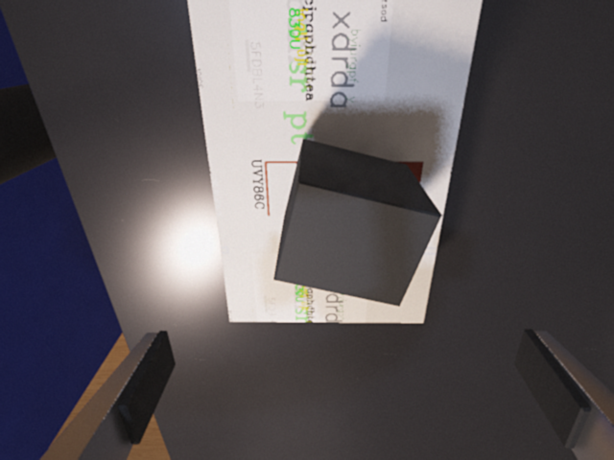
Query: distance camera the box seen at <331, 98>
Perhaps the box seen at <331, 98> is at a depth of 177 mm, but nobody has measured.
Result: ~223 mm.
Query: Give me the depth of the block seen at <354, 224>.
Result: ~175 mm.
